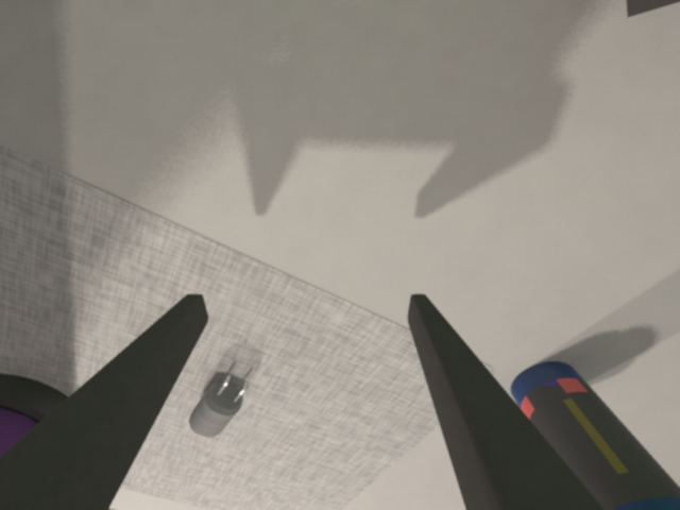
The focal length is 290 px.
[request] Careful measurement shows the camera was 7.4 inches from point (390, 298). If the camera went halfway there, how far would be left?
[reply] 3.7 inches.
